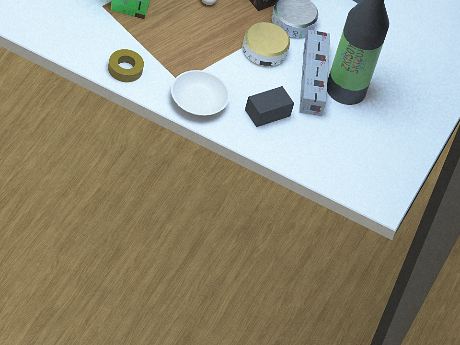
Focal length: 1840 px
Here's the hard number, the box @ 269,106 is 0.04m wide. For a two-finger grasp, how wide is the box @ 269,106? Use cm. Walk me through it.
Actual size ≈ 4.0 cm (from the question)
So the width is 4.0 cm.
